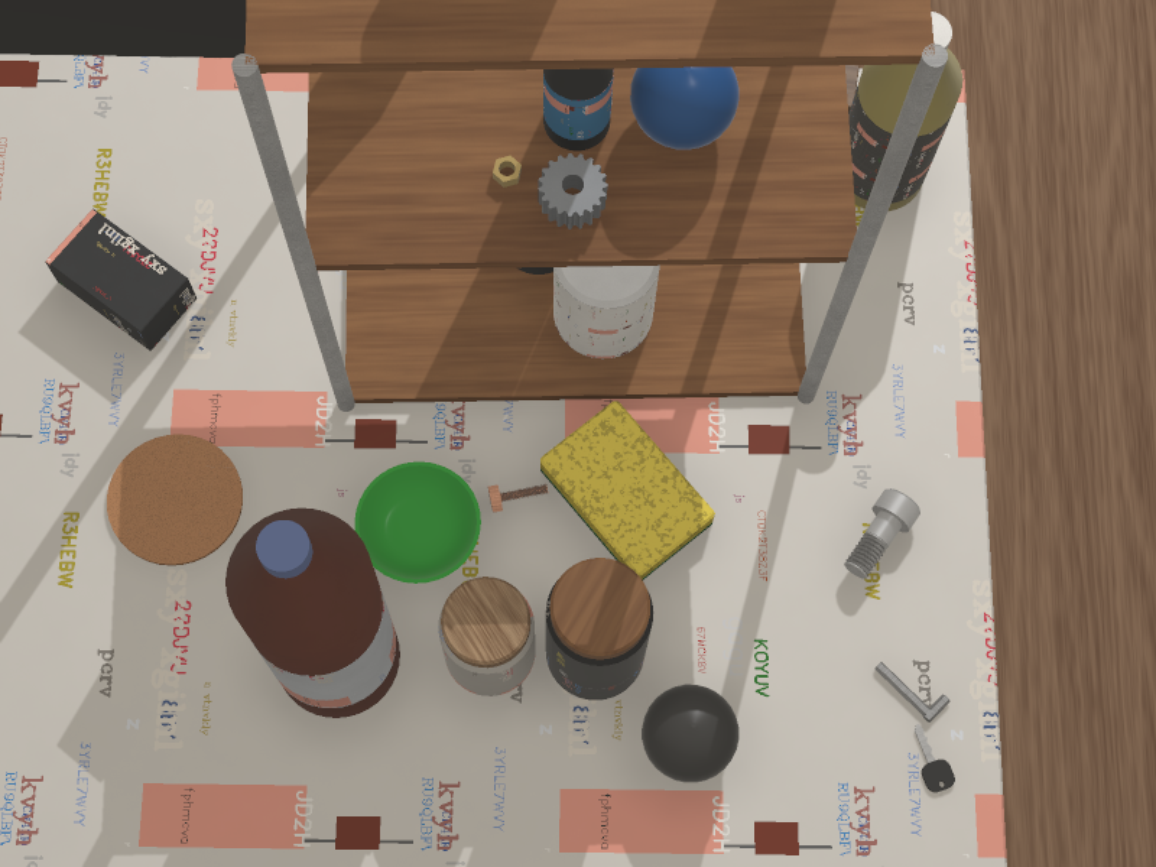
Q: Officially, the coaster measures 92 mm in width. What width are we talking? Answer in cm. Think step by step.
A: Physical size = 9.2 cm (from the question)
No estimate is needed, so the answer is 9.2 cm.
